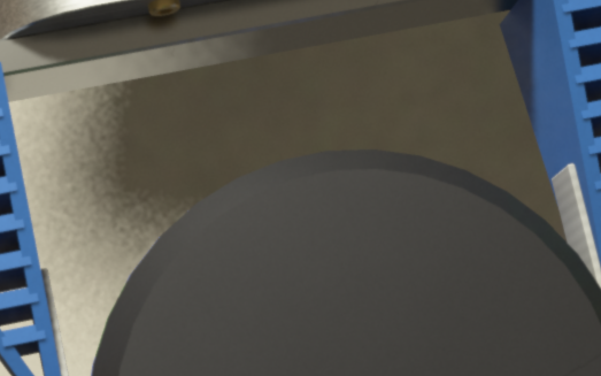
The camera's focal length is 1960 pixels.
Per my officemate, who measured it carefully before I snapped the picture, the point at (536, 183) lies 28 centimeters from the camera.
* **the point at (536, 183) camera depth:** 28 centimeters.
